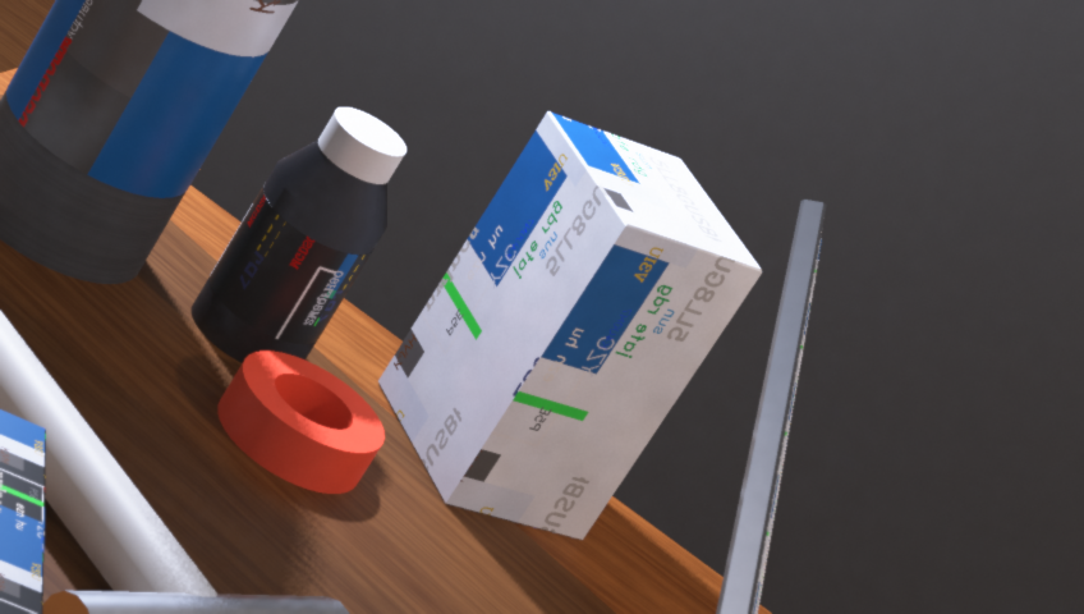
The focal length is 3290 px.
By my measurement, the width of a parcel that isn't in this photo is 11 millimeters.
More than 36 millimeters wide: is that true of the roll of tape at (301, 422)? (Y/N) Y.
